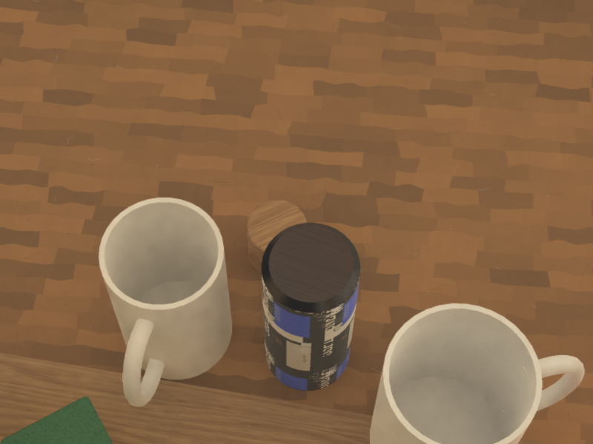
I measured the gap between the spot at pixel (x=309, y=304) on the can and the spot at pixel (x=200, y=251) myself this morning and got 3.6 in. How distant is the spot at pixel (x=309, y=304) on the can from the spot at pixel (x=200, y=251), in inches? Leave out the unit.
3.6
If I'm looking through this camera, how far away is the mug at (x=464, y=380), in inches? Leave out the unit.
22.3
